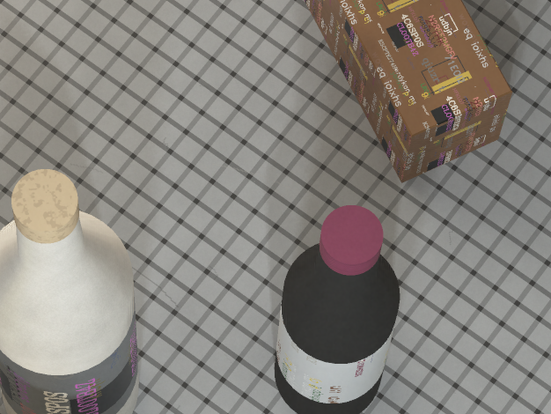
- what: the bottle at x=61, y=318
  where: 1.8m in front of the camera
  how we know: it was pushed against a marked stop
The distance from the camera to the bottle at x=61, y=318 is 1.8m.
